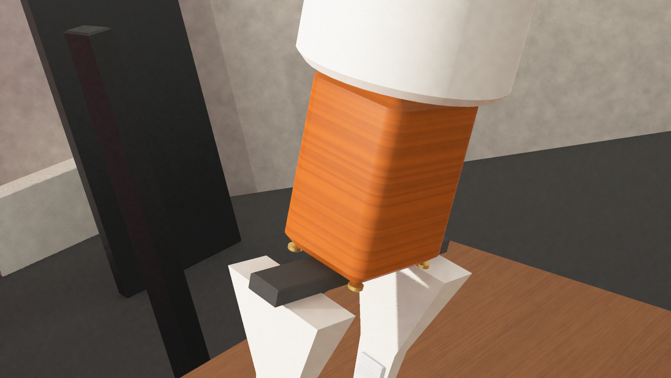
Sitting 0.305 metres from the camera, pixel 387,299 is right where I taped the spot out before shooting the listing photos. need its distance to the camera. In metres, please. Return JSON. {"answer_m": 0.305}
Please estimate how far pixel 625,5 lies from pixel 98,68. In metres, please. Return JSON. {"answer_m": 2.364}
